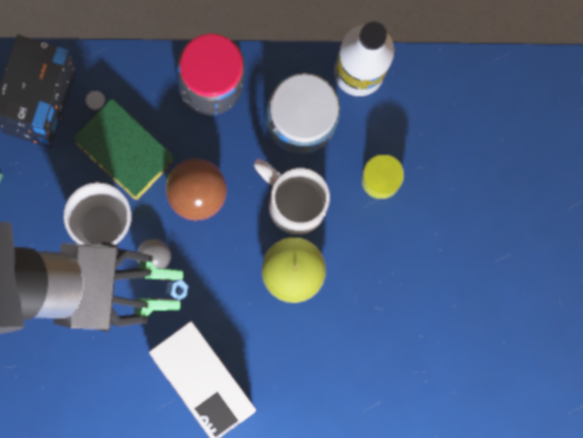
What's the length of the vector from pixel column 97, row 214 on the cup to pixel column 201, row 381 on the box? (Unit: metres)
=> 0.25
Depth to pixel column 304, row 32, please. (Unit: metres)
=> 3.7
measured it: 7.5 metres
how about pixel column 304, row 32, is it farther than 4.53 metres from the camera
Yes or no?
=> yes
